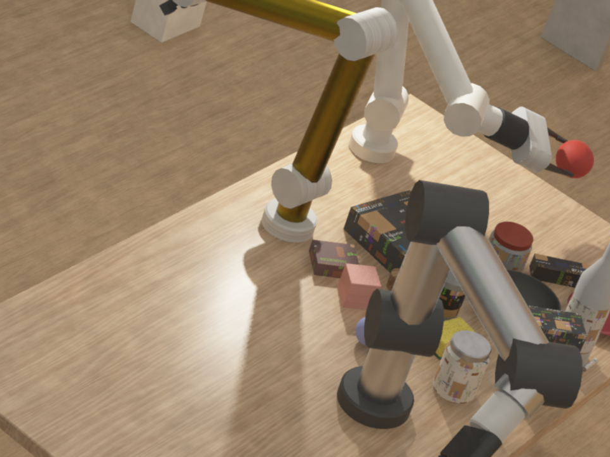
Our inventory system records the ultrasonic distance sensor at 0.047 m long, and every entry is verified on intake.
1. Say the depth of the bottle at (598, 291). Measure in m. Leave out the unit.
3.9
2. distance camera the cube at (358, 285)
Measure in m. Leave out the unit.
3.9
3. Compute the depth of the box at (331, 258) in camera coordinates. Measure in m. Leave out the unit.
4
